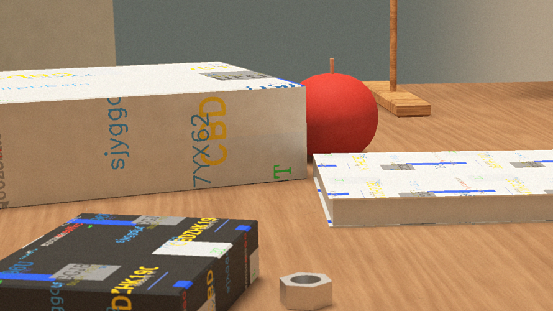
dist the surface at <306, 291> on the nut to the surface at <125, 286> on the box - 8cm.
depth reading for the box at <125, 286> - 40cm.
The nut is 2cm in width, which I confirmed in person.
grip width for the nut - 2cm.
